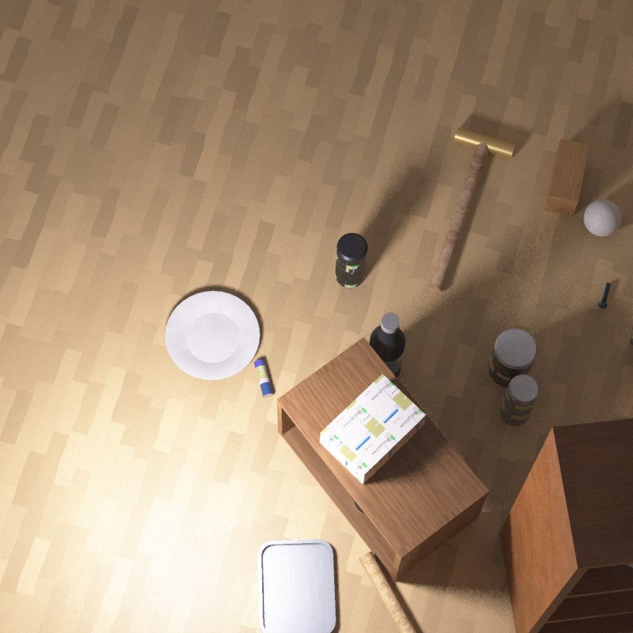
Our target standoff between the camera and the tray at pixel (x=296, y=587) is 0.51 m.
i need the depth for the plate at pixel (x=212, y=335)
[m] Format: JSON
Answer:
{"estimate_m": 2.92}
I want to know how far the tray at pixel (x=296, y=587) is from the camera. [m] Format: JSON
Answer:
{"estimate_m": 2.76}
